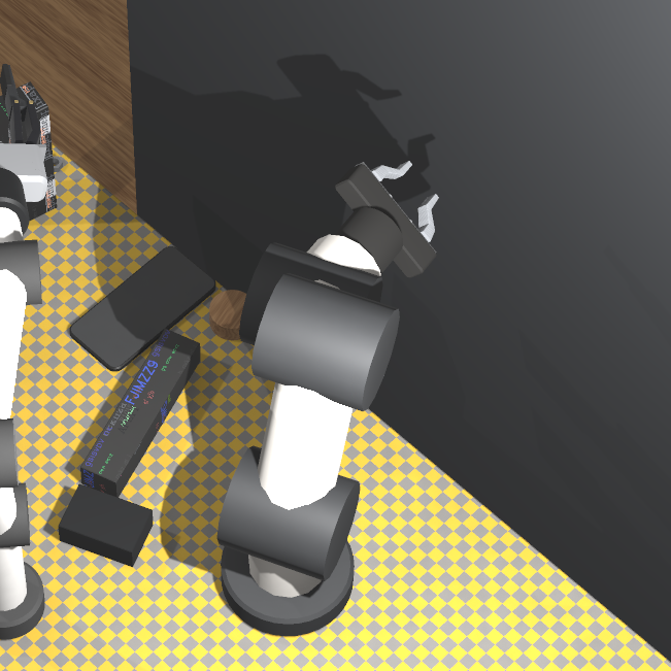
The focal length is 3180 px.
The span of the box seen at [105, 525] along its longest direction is 9 centimeters.
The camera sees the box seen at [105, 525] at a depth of 328 centimeters.
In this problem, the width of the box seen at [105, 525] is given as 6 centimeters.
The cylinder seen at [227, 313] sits 334 centimeters from the camera.
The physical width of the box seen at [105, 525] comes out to 6 centimeters.
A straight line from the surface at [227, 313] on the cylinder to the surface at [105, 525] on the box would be 29 centimeters long.
